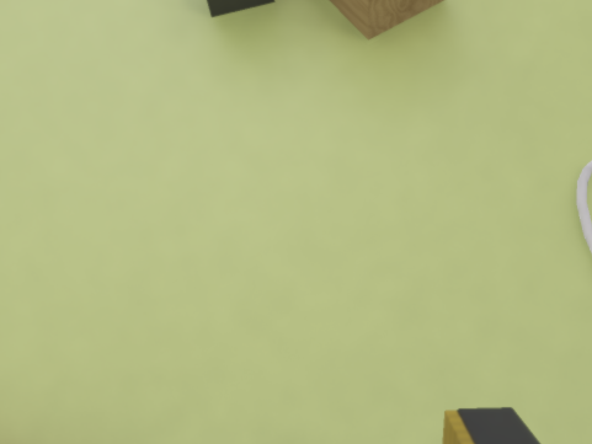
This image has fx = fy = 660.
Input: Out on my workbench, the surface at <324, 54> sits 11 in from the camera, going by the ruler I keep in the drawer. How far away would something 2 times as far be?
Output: 22 in
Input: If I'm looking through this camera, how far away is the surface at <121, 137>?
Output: 10.5 in
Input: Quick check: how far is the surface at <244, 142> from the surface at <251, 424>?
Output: 4.4 in
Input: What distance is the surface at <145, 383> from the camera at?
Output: 8.3 in
